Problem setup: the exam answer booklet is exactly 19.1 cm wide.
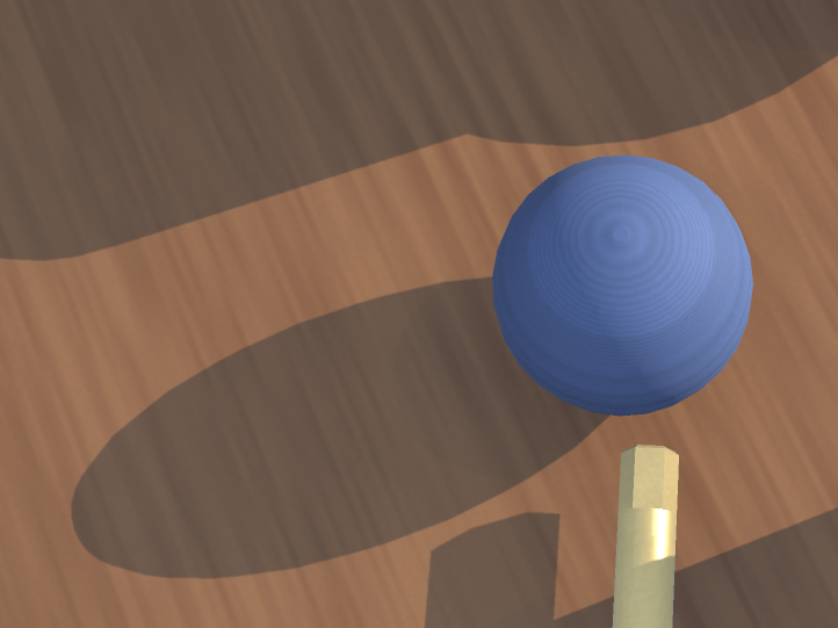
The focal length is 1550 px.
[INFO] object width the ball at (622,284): 3.8 cm
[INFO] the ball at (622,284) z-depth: 21.8 cm
